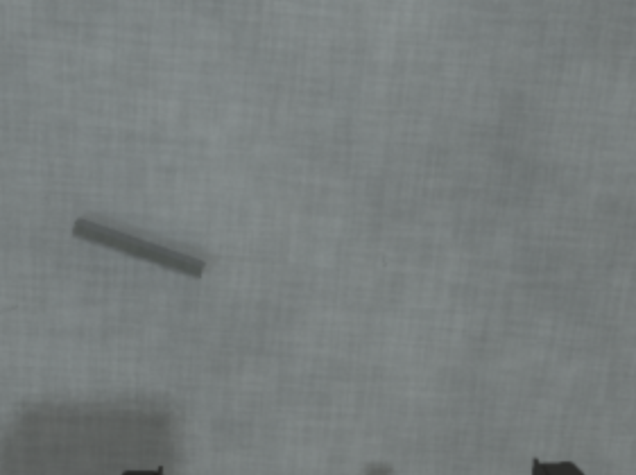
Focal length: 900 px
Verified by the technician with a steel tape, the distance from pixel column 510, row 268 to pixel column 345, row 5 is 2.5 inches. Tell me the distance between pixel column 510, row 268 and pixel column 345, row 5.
2.5 inches
